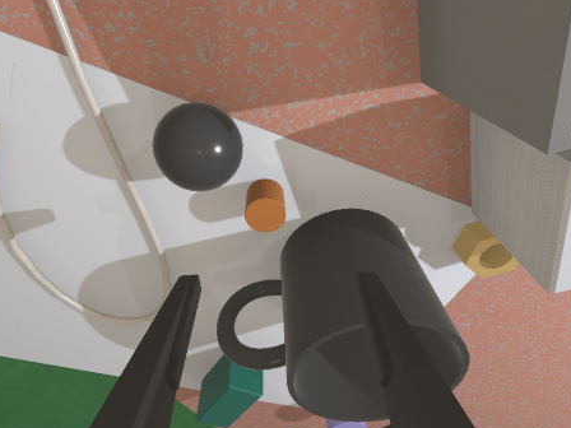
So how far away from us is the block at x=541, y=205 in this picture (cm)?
13.4 centimetres

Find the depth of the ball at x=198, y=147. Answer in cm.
13.1 centimetres

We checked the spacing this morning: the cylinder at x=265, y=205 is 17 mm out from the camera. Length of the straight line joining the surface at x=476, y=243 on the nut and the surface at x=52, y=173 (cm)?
24 centimetres

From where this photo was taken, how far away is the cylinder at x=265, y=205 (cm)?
About 16.7 centimetres, going by the photo. Is 17 mm a typo?

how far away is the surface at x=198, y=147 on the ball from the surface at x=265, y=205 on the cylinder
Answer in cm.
4.9 centimetres

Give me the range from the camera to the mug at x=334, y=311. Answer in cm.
14.1 centimetres

